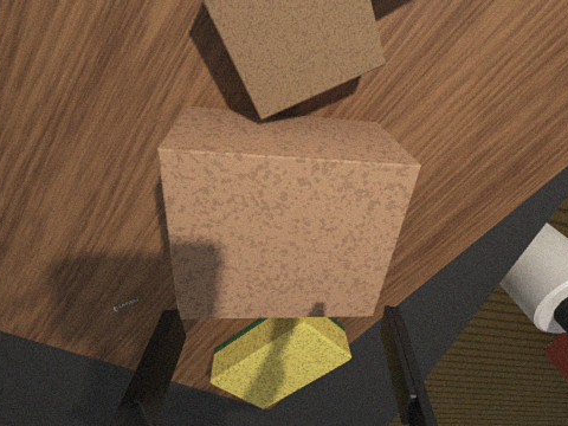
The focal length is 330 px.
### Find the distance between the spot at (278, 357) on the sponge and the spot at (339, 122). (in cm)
21.1 centimetres

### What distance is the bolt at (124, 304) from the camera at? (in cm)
29.4 centimetres

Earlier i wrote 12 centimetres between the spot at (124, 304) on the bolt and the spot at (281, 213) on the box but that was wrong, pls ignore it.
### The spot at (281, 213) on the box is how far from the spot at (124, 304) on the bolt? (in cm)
20.1 centimetres

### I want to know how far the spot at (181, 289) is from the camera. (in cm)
19.2 centimetres

